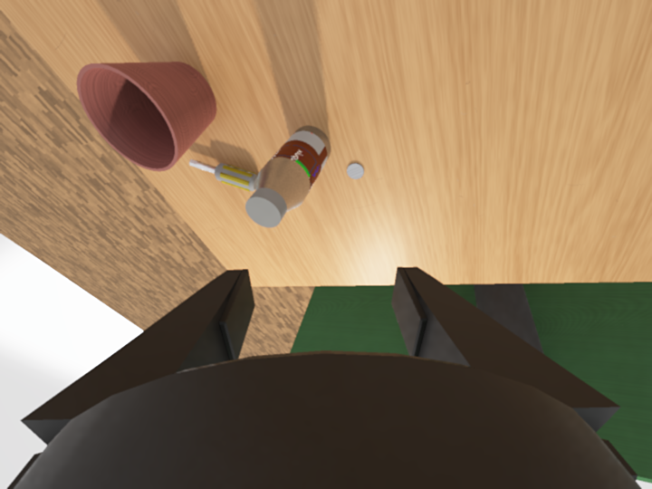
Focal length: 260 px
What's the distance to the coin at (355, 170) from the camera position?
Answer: About 29 cm.
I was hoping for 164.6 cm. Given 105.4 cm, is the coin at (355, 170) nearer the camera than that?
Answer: Yes
